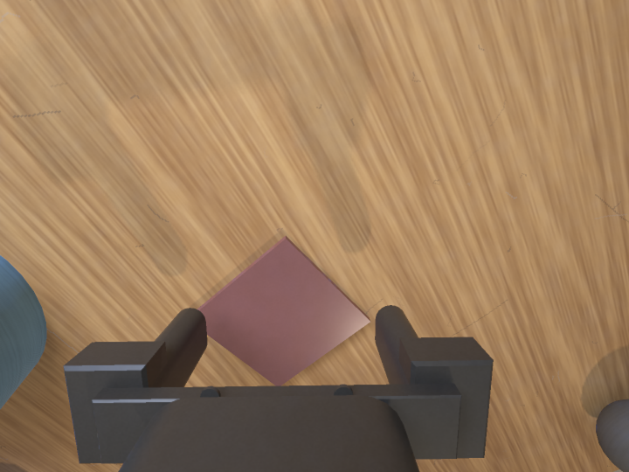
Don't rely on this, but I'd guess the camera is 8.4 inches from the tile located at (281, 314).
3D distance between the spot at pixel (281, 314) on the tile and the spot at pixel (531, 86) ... 5.6 inches
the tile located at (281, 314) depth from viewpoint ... 6.9 inches
